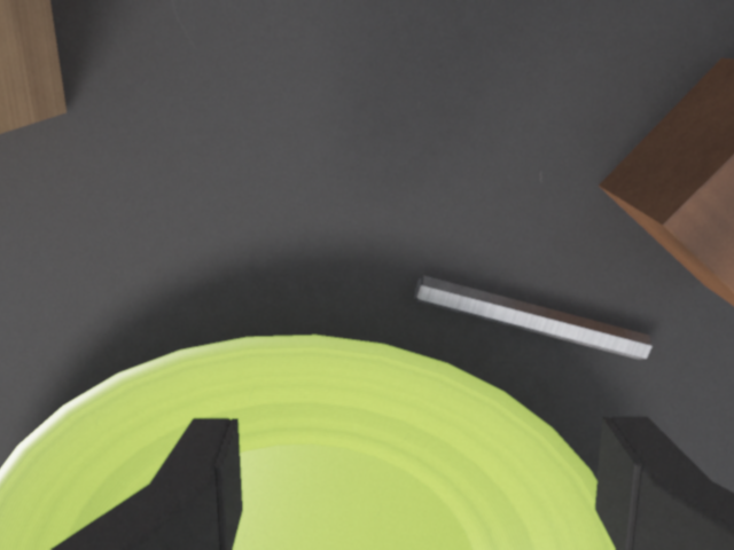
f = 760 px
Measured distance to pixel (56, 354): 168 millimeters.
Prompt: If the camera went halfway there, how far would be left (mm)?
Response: 84

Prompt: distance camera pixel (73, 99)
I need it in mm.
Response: 151

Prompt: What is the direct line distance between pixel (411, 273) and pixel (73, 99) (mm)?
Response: 78

